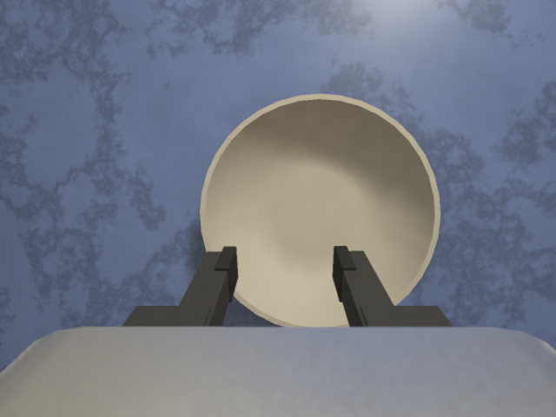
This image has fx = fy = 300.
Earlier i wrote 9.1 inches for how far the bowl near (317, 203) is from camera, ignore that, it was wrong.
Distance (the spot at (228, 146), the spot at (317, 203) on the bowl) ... 2.6 inches
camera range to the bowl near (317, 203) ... 7.7 inches
